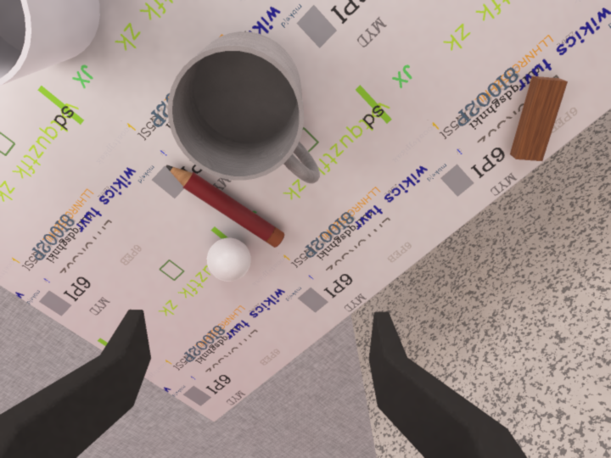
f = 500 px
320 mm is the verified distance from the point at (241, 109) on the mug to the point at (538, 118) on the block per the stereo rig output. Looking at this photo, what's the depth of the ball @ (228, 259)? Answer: It's 569 mm away.
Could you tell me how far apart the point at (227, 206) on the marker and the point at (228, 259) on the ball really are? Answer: 61 mm
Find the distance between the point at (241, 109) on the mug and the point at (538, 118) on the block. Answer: The answer is 320 mm.
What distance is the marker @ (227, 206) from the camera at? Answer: The depth is 569 mm.
